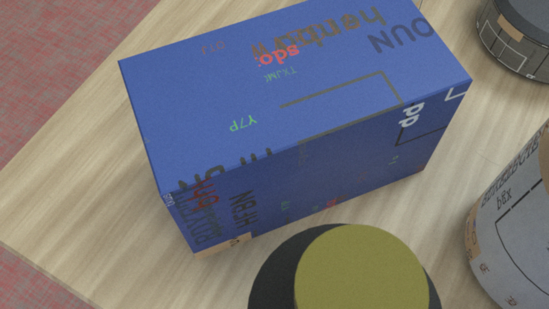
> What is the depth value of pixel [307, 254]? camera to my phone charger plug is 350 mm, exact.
111 mm
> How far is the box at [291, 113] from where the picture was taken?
176 mm
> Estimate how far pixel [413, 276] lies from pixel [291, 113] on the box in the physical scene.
84 mm
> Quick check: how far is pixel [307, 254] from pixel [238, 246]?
127 mm
